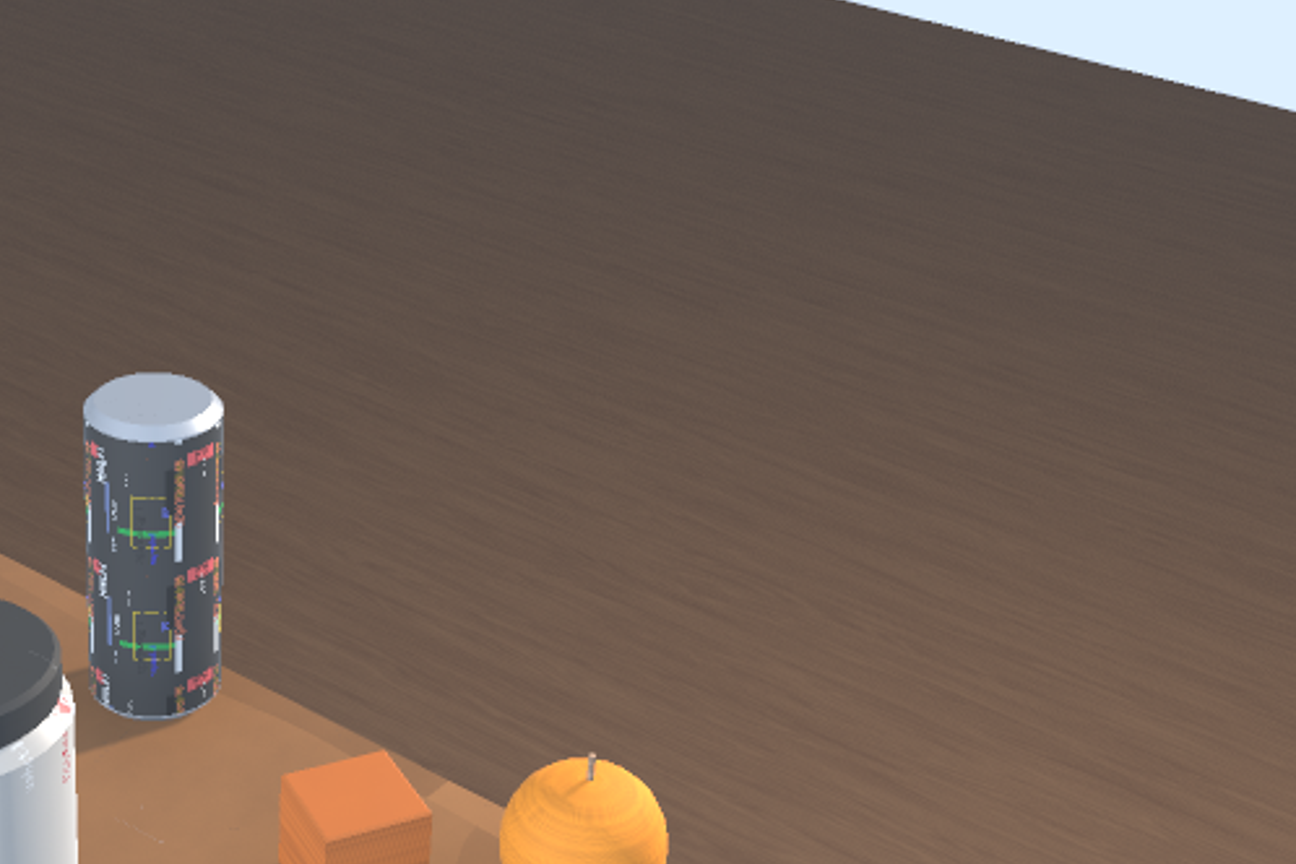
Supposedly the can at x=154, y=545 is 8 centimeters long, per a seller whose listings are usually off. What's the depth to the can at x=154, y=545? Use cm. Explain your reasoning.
Real size ~ 14.0 cm
Endpoints: (153, 373), (153, 719)
Apparent size = 719 - 373 = 346 px
Focal length ~ 2110 px
Distance = focal length * real size / apparent size = 2110 * 14.0 / 346 = 85.4 cm
